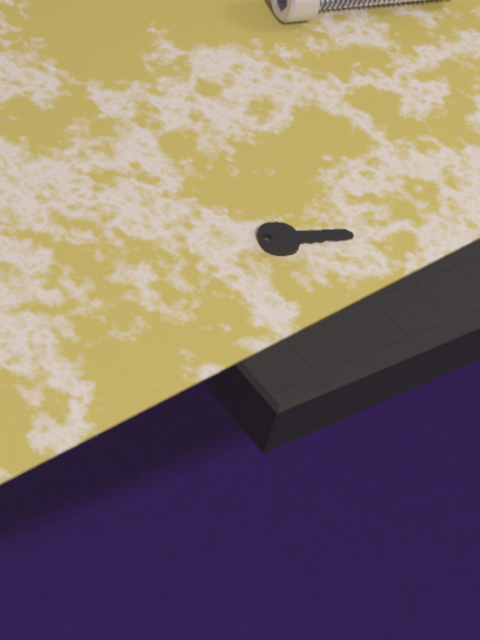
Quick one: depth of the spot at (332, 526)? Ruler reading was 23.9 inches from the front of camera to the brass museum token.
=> Around 71.4 inches.
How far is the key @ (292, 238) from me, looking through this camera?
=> I'd estimate 28.9 inches.
